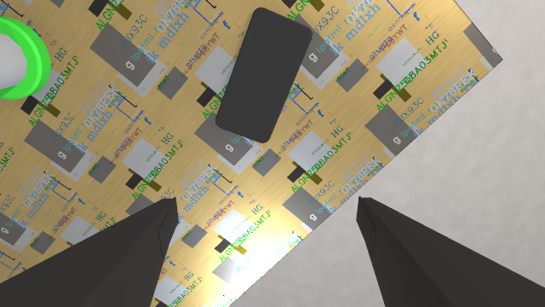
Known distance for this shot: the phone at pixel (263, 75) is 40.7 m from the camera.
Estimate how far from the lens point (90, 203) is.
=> Depth: 47.2 cm.
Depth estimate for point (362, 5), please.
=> 38.9 cm or so.
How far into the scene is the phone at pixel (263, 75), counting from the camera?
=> It looks closer to 40.7 cm, so I'd double-check that 40.7 m.
